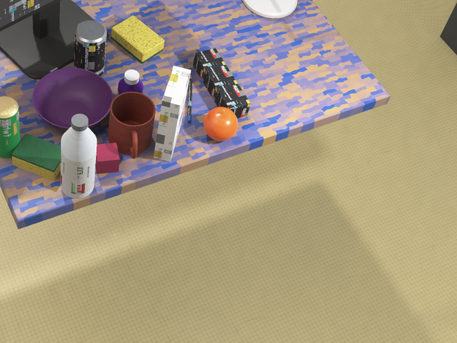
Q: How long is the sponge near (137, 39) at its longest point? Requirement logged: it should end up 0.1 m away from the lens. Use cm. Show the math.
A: Distance from the camera ≈ 183.6 cm
Edges: (118, 23), (156, 54)
Apparent span = √((156 - 118)² + (54 - 23)²) = 49 px
Focal length ≈ 820 px
Real span = distance from the camera · apparent span / focal length = 183.6 · 49 / 820 = 11.0 cm
